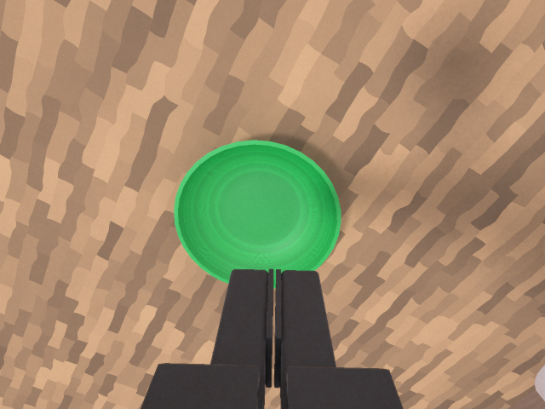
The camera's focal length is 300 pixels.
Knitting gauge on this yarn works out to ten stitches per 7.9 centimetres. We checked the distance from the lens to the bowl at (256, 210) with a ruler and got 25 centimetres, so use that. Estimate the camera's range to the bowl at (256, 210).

25 centimetres.

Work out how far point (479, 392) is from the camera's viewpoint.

The camera is 34.3 centimetres from point (479, 392).

